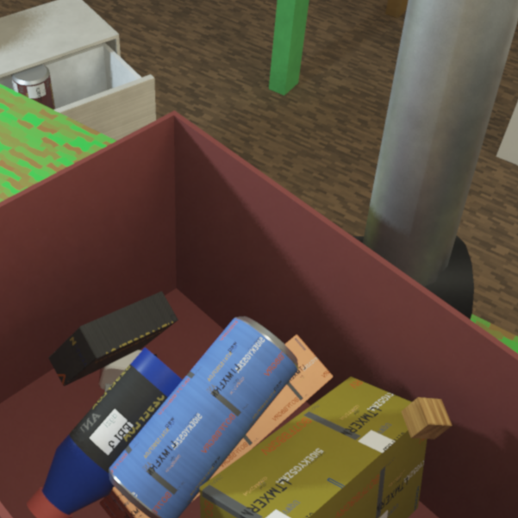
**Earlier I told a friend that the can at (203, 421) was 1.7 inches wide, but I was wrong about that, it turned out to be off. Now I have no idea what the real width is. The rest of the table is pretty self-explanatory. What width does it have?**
2 inches or so.

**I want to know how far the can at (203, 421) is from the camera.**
Estimated at 18.4 inches.

